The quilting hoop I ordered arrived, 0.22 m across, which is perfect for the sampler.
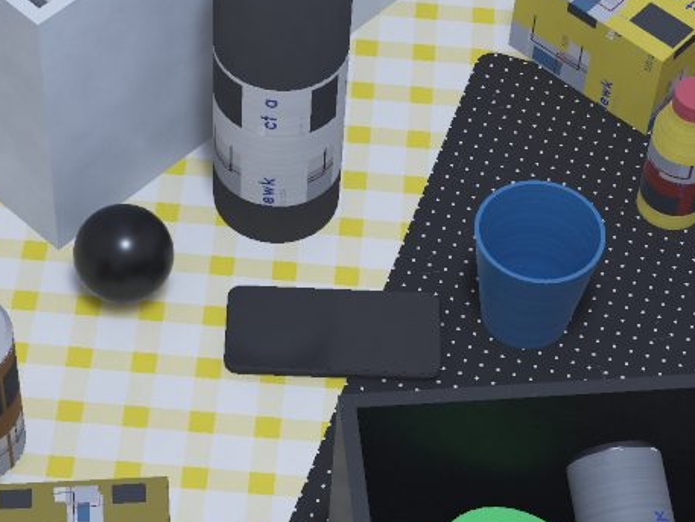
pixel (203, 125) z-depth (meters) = 1.57
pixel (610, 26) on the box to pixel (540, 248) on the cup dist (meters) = 0.18
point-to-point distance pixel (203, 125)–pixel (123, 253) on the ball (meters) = 0.16
